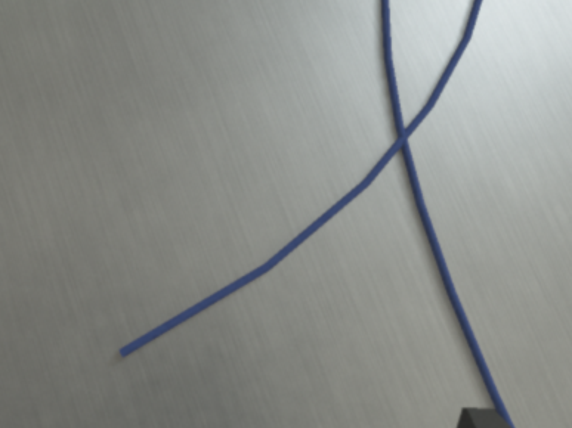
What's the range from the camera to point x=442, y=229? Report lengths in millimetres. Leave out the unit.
221
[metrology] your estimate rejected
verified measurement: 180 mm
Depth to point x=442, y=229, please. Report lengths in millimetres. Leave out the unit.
180
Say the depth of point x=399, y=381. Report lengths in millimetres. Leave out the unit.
173
